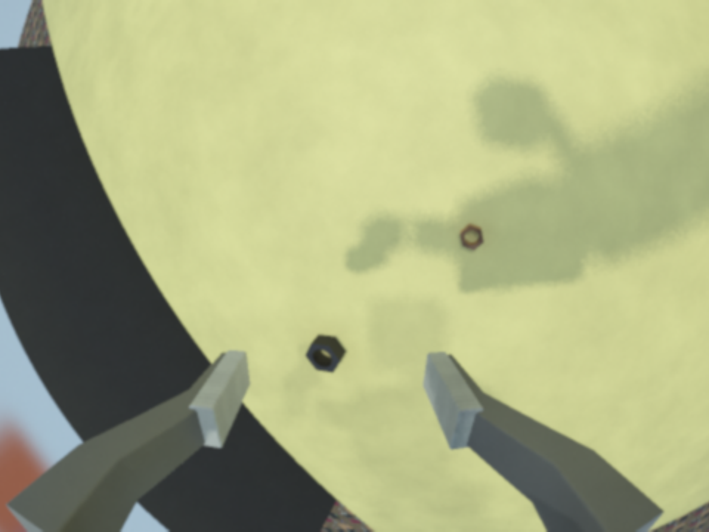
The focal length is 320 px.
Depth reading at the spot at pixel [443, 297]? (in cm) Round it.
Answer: Looks like 20 cm.
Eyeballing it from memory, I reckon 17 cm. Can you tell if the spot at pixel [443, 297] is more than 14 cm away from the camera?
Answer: yes
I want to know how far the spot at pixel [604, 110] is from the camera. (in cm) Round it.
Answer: Somewhere near 12 cm.
